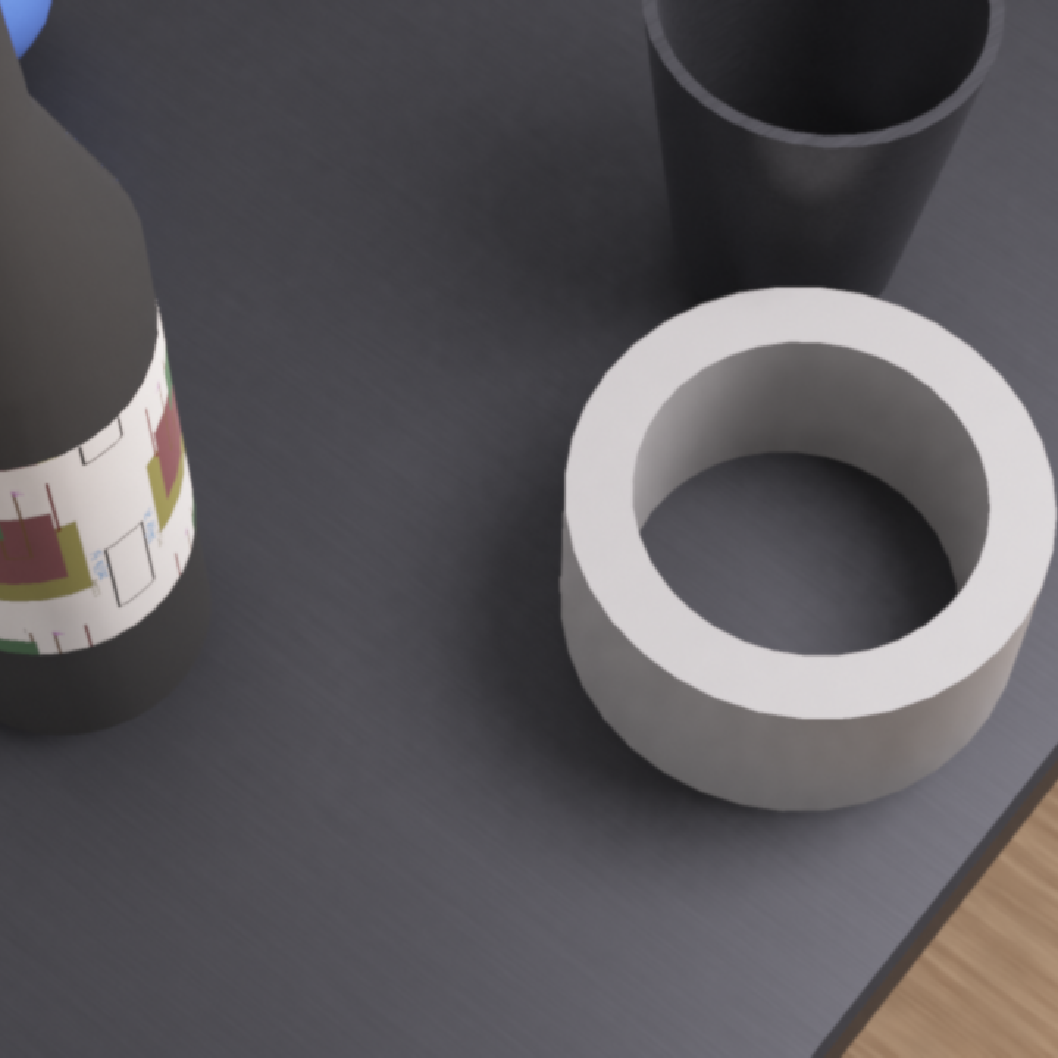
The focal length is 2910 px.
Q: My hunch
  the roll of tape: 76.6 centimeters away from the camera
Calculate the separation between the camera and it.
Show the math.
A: Actual size ≈ 10.1 cm
Edge pixels: (566, 471), (1026, 624)
Size in the image = √((1026 - 566)² + (624 - 471)²) = 485 px
Depth = focal length × actual size / size in the image = 2910 × 10.1 / 485 = 60.6 cm
